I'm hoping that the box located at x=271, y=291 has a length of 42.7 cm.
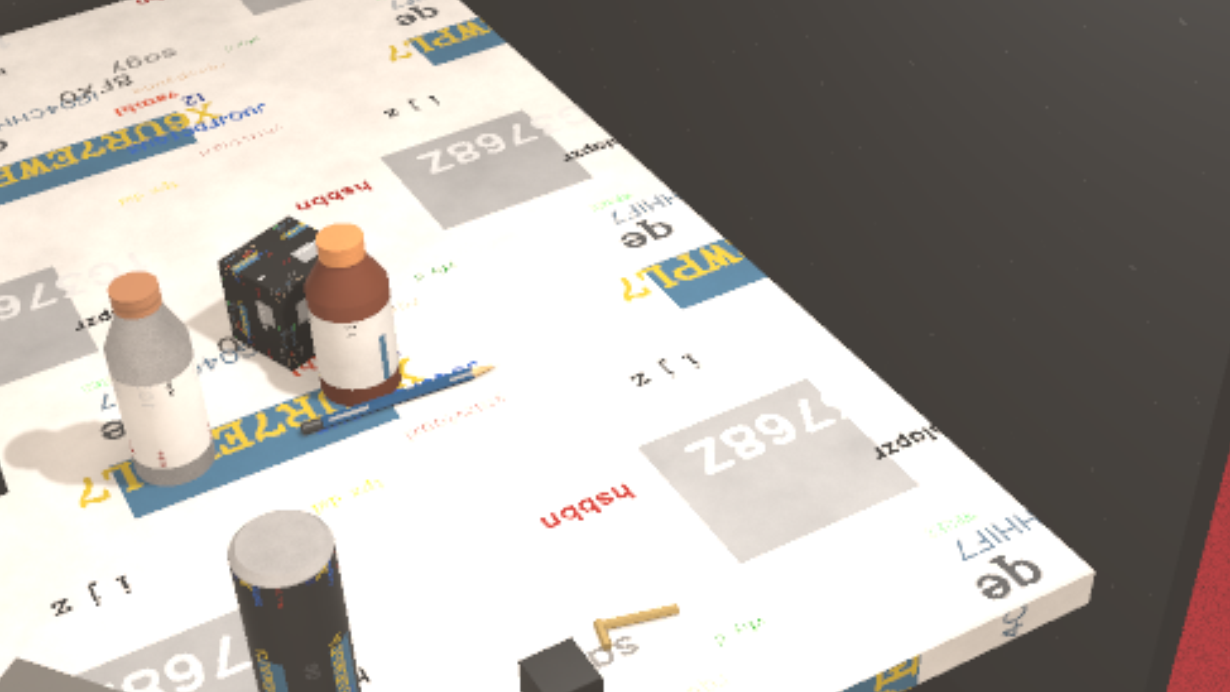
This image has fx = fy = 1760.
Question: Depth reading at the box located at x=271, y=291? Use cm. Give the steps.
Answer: Physical size ≈ 8.5 cm
Opposite edges: (265, 354), (268, 227)
Size in pixels = √((268 − 265)² + (354 − 227)²) = 127 px
Depth = focal length × physical size ÷ size in pixels = 1760 × 8.5 ÷ 127 = 117.8 cm
